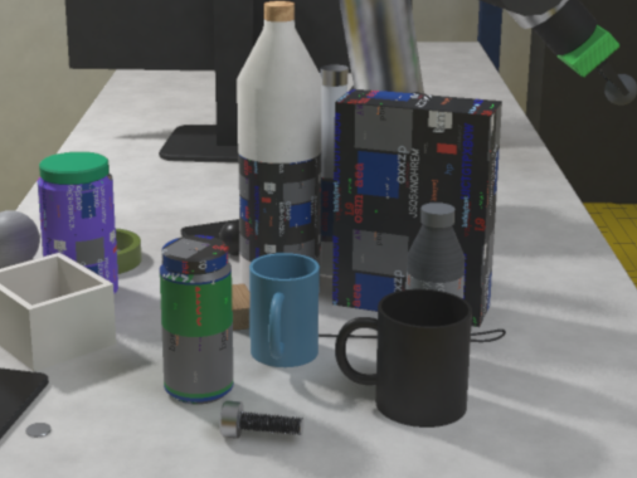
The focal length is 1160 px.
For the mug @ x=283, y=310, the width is 0.064 metres.
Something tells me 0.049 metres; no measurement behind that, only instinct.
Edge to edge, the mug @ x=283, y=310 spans 0.064 metres.
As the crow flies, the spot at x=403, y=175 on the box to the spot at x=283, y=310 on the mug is 0.19 metres.
